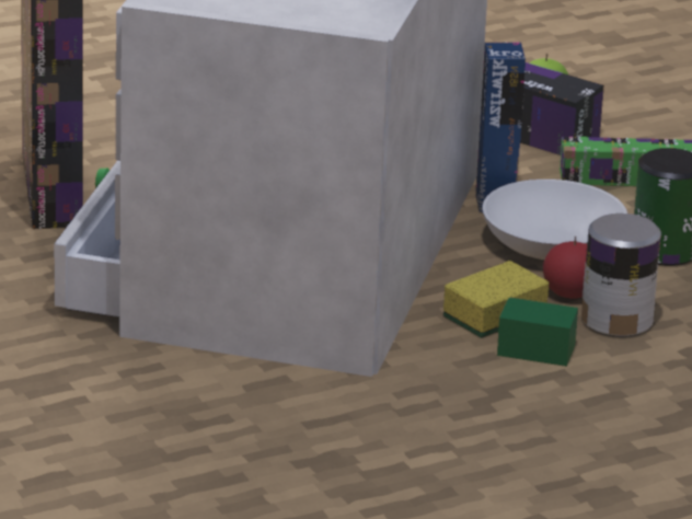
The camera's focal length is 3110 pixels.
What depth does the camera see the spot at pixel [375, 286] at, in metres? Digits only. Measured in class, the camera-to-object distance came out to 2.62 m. 2.62
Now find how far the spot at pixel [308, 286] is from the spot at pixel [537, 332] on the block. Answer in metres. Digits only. 0.21
